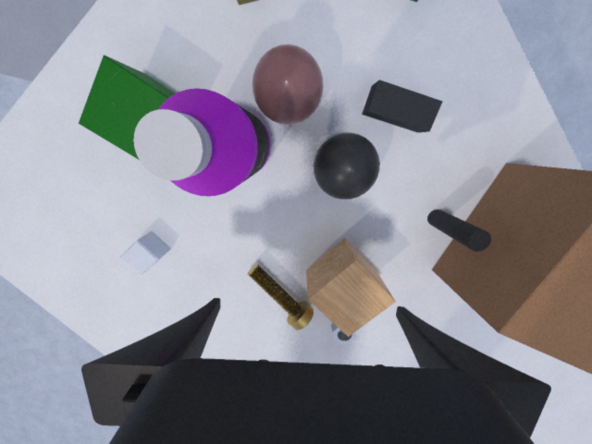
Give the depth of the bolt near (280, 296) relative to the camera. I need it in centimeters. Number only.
26.9
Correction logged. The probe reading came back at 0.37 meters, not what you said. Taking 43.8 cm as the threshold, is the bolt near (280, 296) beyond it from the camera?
No
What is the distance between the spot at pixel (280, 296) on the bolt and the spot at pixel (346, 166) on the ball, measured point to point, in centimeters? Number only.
20.9
